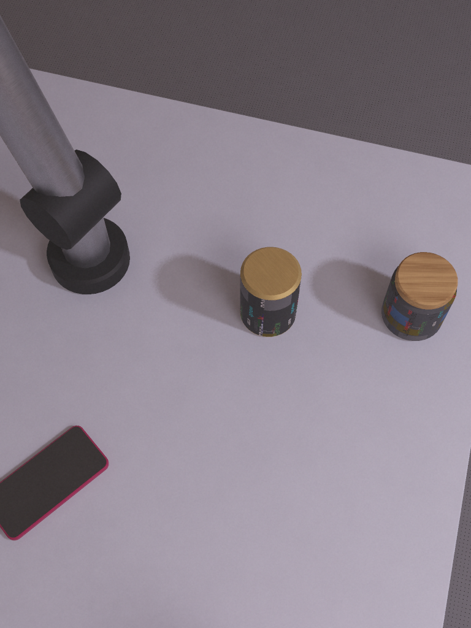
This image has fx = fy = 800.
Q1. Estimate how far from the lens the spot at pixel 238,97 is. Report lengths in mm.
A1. 2284 mm or so.

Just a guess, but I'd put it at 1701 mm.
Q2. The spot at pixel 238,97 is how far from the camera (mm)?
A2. Roughly 2284 mm from the viewpoint.

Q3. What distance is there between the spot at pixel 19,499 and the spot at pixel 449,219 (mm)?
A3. My estimate is 683 mm.

